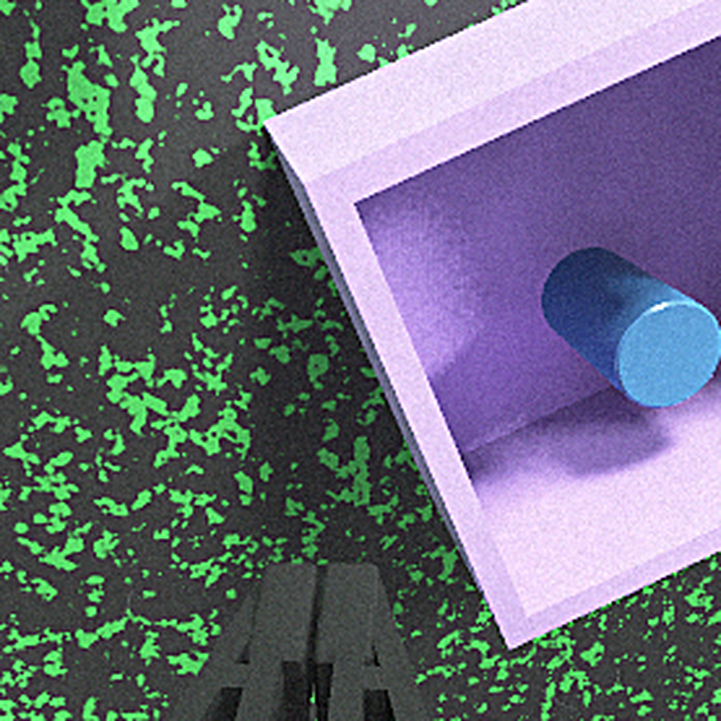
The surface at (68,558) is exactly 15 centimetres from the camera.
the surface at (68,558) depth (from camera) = 15 centimetres
